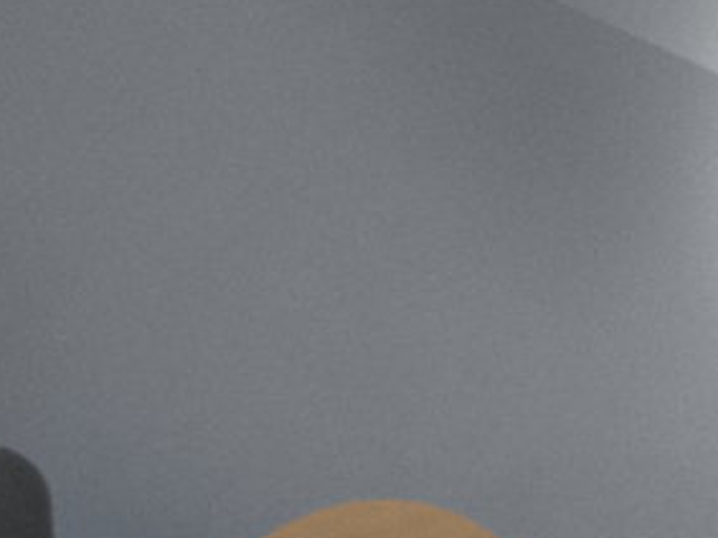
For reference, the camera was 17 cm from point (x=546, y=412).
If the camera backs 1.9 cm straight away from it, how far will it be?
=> It works out to 18.9 cm.
